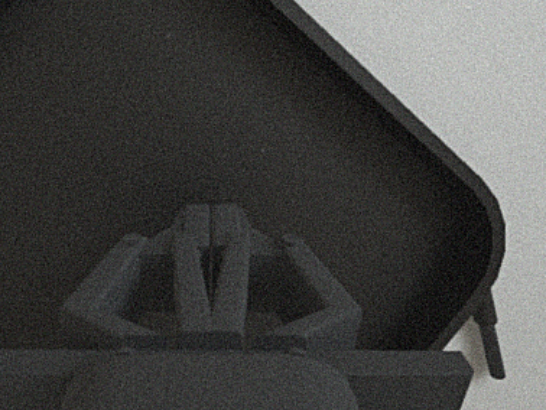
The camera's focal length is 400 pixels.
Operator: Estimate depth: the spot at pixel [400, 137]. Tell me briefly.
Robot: Depth: 17 cm.
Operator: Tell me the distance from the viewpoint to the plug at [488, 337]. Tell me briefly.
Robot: Depth: 21 cm.
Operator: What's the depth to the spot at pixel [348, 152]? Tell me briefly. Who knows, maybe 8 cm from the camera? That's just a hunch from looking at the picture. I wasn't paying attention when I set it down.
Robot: Looks like 17 cm.
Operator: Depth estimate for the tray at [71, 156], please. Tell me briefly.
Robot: Looks like 14 cm.
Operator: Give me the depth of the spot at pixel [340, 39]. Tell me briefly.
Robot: Close to 16 cm.
